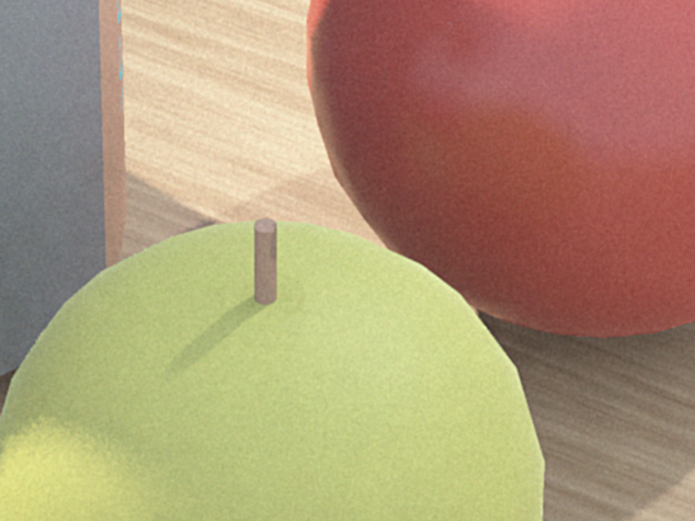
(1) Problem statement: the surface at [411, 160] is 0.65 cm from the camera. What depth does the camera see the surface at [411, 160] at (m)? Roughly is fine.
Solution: That 0.65 cm doesn't fit this picture. I'd estimate 0.65 metres.
